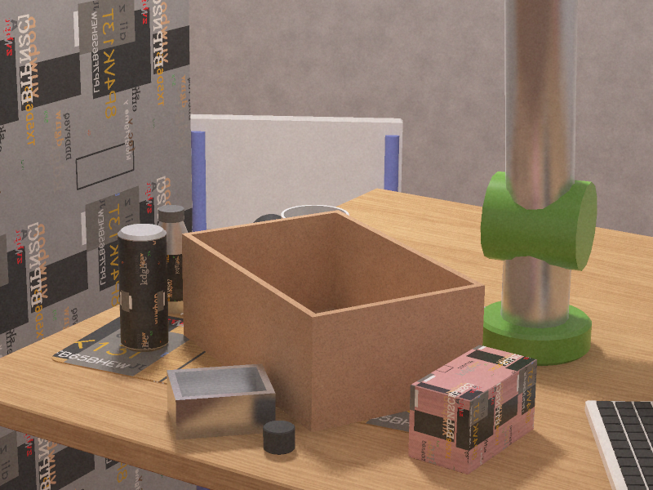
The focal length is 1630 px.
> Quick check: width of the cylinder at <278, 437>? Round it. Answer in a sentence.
My estimate is 3 cm.
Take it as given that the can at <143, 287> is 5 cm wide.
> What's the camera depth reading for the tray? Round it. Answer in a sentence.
The camera is 153 cm from the tray.
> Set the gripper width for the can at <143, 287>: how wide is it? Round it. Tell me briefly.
5 cm
